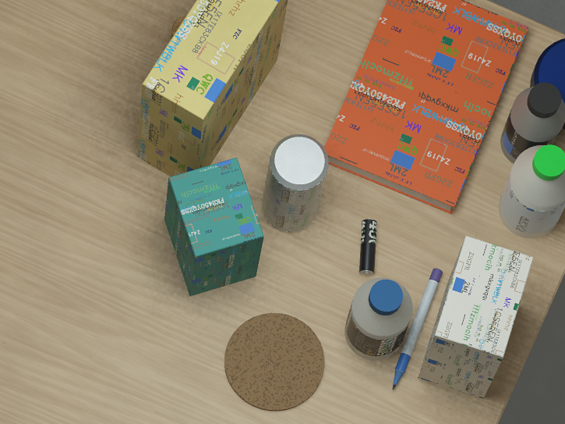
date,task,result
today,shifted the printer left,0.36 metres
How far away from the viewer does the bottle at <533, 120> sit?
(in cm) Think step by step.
Actual size ~ 5.0 cm
Opposite edges: (509, 114), (559, 134)
Apparent size = sqrt((559 - 509)**2 + (134 - 114)**2) = 54 px
Focal length ~ 3380 px
Distance from the camera = focal length * actual size / apparent size = 3380 * 5.0 / 54 = 313.0 cm
